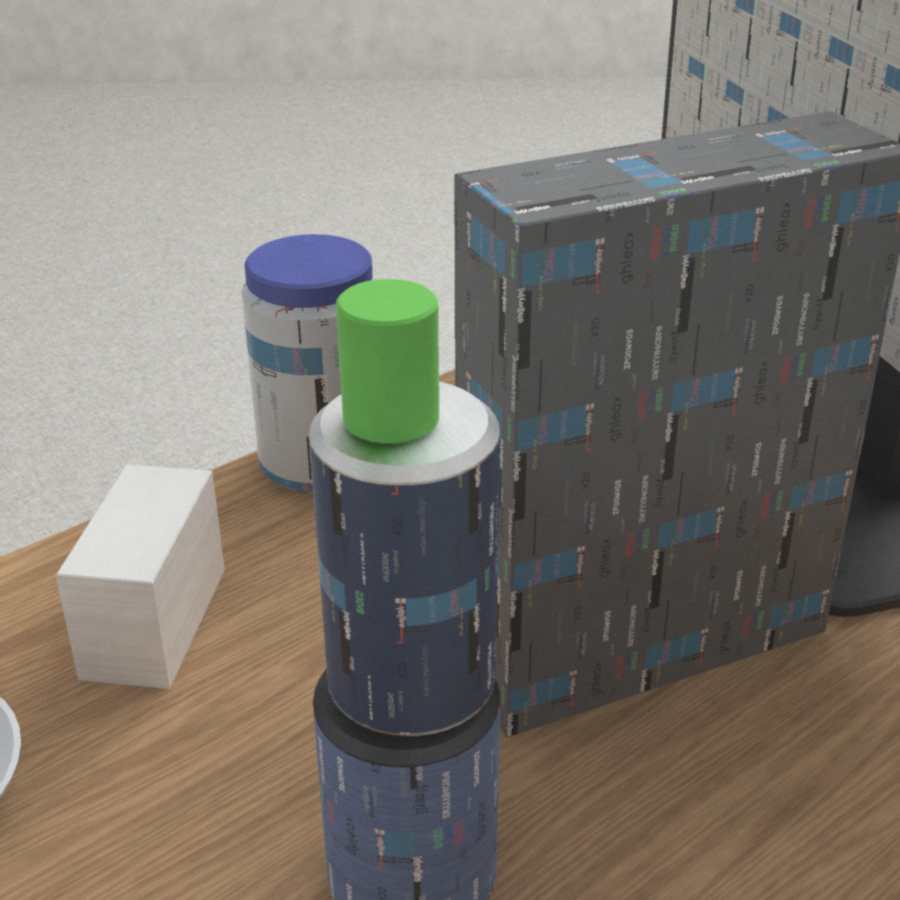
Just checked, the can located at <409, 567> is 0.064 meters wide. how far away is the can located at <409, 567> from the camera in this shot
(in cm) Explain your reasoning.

Actual size ~ 6.4 cm (from the question)
Endpoints: (318, 566), (497, 553)
Size in the image = sqrt((497 - 318)**2 + (566 - 553)**2) = 179 px
Focal length ~ 1300 px
Distance = focal length * actual size / size in the image = 1300 * 6.4 / 179 = 46.5 cm
